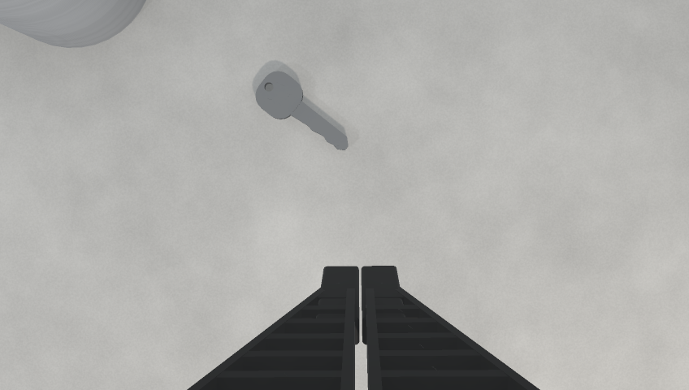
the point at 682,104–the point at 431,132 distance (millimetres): 112
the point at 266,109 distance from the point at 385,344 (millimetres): 156
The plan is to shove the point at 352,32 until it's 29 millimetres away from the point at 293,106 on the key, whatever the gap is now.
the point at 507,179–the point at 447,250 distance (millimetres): 42
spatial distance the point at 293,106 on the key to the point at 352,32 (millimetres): 42
